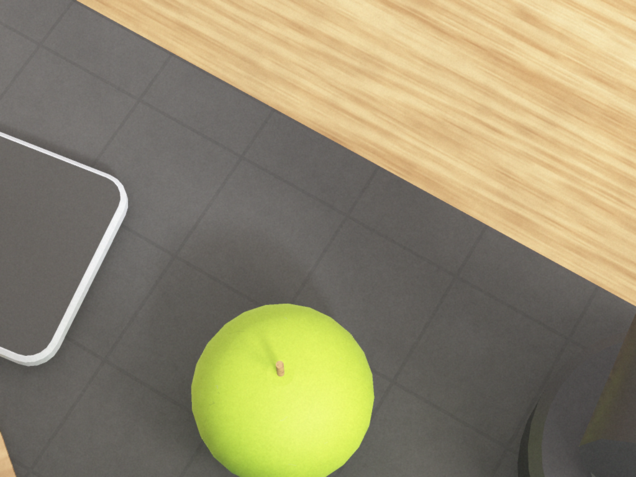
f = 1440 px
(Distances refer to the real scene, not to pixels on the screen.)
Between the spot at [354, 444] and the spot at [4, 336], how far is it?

134 mm

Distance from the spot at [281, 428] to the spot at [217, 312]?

81 mm

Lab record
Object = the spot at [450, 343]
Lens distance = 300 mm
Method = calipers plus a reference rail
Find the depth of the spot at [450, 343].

300 mm

